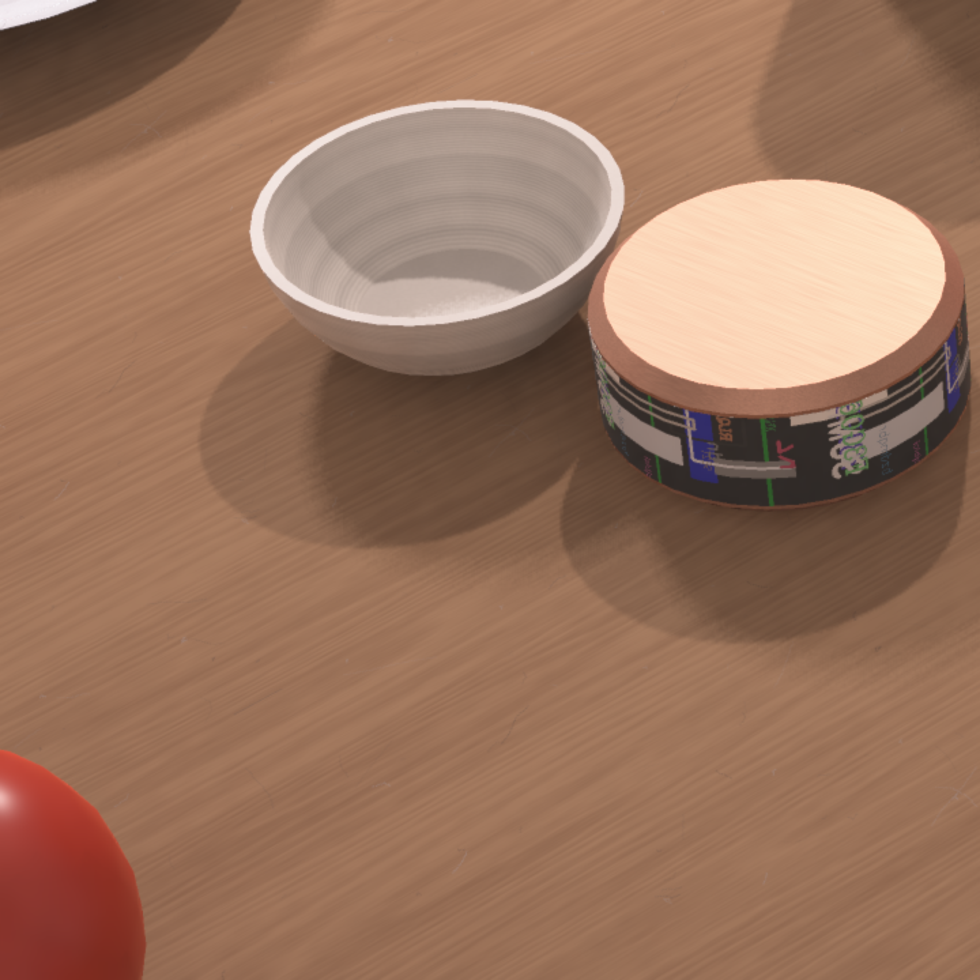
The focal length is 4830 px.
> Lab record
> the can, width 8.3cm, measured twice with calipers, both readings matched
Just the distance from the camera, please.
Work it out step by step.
True size ≈ 8.3 cm (given)
Edge pixels: (593, 358), (967, 332)
Size in the image = √((967 − 593)² + (358 − 332)²) = 375 px
Depth = focal length × true size ÷ size in the image = 4830 × 8.3 ÷ 375 = 106.9 cm
